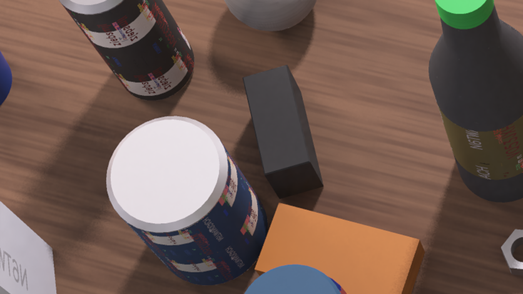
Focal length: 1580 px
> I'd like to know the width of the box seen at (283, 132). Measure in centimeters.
The box seen at (283, 132) measures 3.4 cm across.
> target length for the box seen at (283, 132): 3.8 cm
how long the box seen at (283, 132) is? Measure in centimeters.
The longest visible dimension of the box seen at (283, 132) is 8.1 cm.
